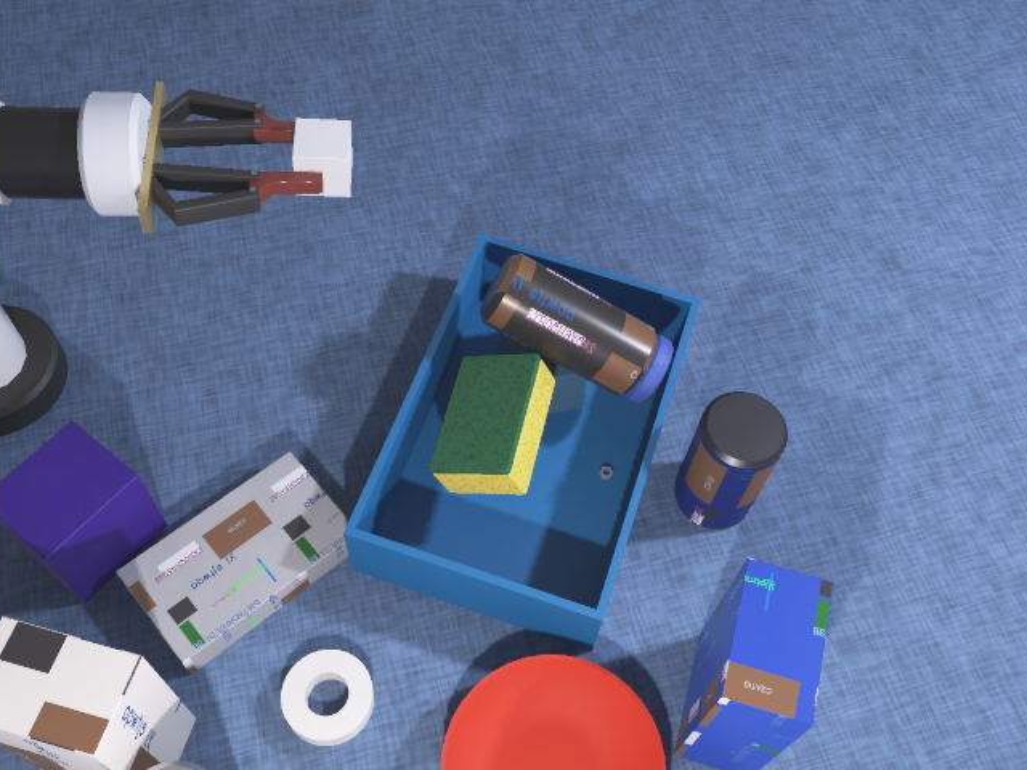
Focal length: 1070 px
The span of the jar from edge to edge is 6 cm.
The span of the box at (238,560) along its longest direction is 15.7 cm.
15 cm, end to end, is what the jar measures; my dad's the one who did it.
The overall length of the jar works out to 15 cm.
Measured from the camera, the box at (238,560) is 80.2 cm away.
